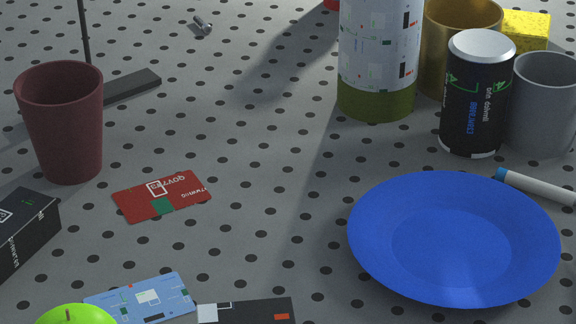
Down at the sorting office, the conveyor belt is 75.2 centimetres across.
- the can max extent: 13.4 centimetres.
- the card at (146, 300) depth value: 82.5 centimetres.
